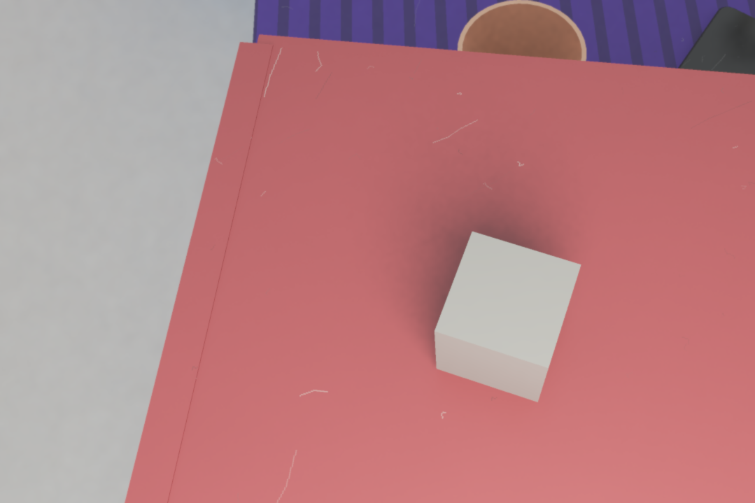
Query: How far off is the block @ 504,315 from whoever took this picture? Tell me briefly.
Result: I'd say 188mm.
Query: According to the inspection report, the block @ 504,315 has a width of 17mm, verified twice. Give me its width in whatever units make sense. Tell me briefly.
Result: 17mm wide.
